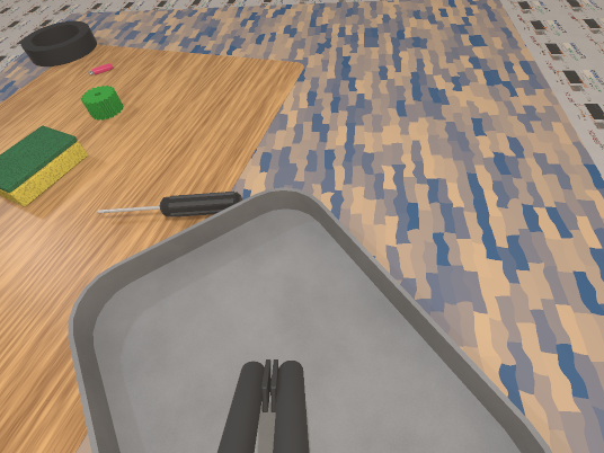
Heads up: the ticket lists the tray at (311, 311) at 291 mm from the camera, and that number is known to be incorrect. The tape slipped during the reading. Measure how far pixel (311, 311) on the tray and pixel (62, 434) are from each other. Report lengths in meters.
Approx. 0.181 meters
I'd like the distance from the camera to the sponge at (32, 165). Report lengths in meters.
Approx. 0.336 meters
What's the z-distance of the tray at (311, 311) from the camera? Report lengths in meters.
Approx. 0.247 meters
